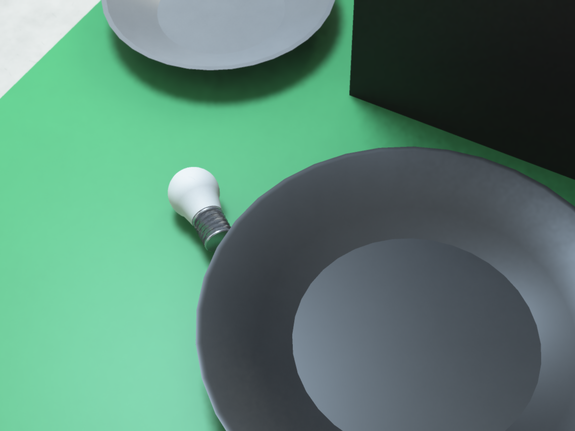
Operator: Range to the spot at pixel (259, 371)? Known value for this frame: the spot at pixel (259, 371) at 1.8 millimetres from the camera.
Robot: Roughly 434 millimetres. The 1.8 millimetres figure must have the wrong number or unit.
